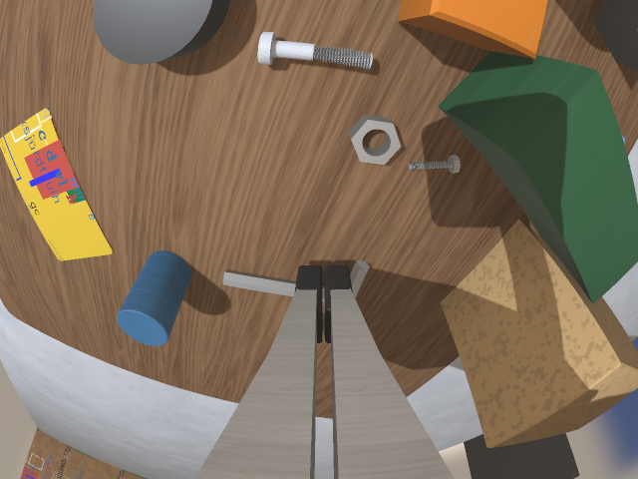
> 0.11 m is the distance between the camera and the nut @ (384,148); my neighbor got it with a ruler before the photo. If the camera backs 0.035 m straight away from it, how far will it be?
0.145 m
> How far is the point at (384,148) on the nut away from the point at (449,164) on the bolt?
0.028 m
